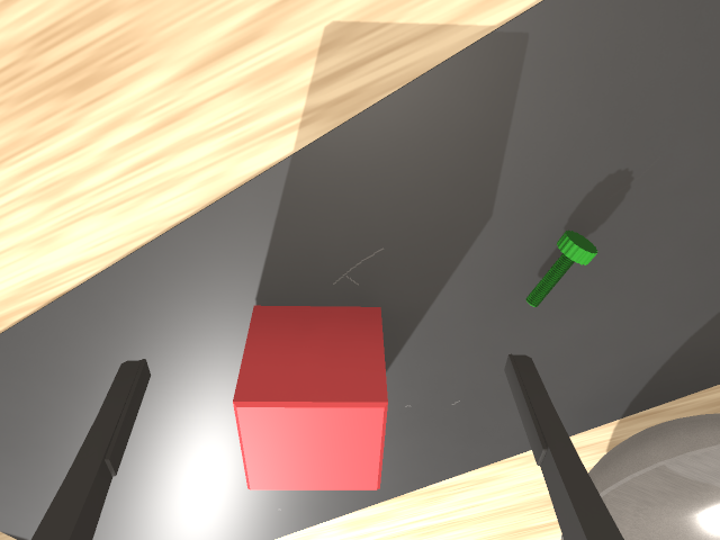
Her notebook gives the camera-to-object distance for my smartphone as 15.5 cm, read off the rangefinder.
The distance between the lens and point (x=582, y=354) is 25.4 cm.
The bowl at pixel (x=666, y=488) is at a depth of 31.8 cm.
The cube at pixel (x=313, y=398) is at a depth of 19 cm.
